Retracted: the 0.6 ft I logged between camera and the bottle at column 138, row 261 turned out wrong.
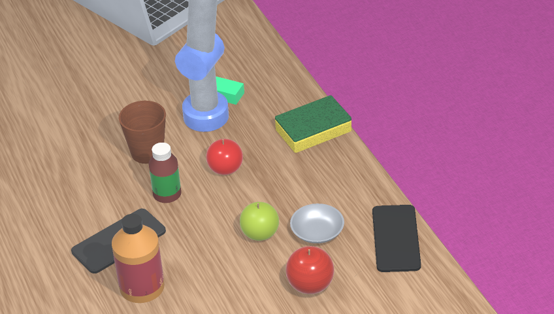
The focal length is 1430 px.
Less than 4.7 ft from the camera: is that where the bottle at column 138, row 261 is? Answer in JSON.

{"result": false}

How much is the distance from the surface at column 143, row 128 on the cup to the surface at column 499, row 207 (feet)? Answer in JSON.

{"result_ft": 3.5}

